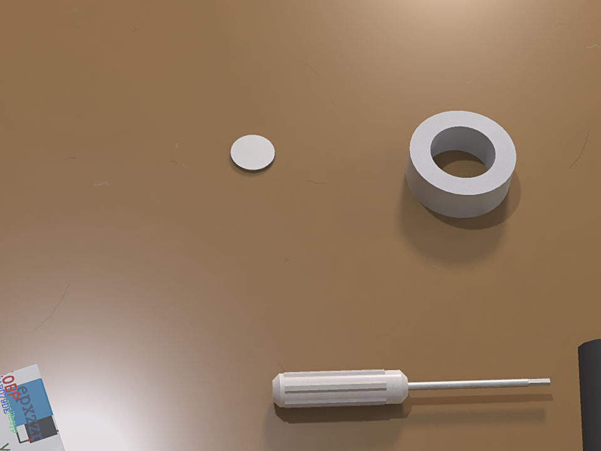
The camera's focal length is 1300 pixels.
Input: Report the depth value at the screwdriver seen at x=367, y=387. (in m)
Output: approx. 0.563 m
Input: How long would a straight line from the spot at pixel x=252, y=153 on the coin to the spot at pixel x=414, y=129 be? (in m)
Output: approx. 0.085 m
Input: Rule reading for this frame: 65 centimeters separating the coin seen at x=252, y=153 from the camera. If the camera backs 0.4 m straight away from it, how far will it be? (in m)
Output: 1.05 m
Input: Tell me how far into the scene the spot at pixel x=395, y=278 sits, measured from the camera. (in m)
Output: approx. 0.613 m
